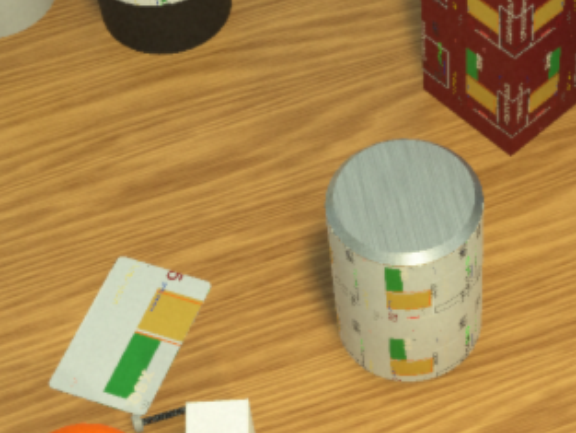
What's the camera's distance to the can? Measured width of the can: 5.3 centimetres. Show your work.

True size ≈ 5.3 cm (from the question)
Edges: (332, 259), (481, 259)
Size in pixels = 481 − 332 = 149 px
Focal length ≈ 1760 px
Depth = focal length × true size / size in pixels = 1760 × 5.3 / 149 = 62.6 cm
